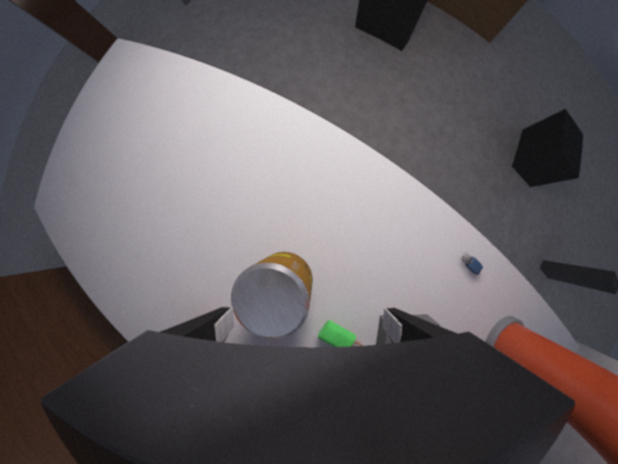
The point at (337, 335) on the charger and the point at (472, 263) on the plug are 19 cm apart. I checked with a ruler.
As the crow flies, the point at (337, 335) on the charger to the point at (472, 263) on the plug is 19 cm.
